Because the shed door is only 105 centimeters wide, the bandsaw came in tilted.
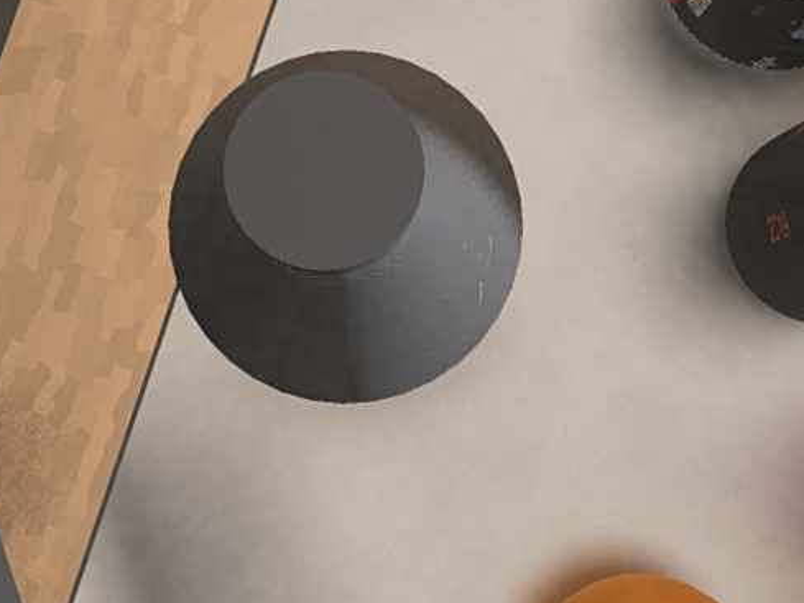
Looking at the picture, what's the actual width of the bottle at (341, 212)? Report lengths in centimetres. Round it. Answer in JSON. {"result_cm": 7}
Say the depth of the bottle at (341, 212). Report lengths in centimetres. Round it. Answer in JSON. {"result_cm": 26}
